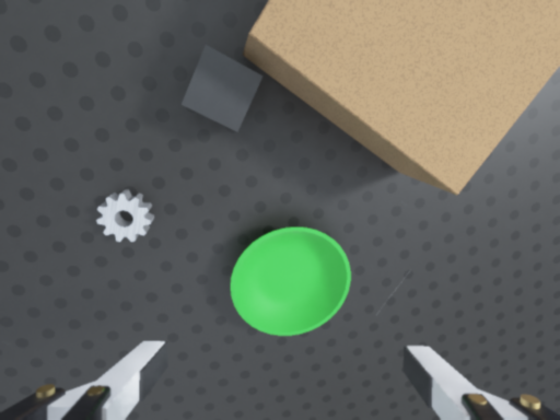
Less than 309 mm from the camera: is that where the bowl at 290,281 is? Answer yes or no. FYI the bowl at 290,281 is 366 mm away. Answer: No
